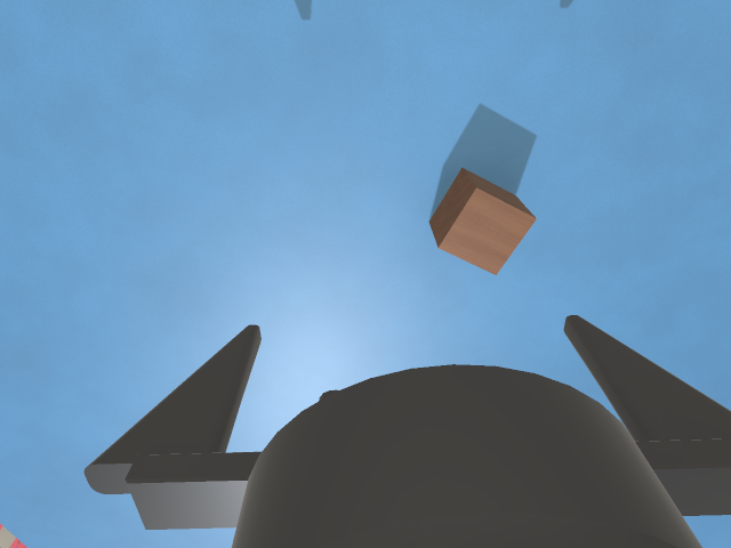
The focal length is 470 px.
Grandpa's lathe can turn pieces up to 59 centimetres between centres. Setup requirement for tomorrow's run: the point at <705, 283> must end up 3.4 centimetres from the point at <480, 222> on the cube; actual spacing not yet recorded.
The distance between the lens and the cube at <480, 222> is 17.4 centimetres.
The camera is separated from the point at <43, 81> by 17.4 centimetres.
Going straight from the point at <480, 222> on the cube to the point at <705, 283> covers 12.5 centimetres.
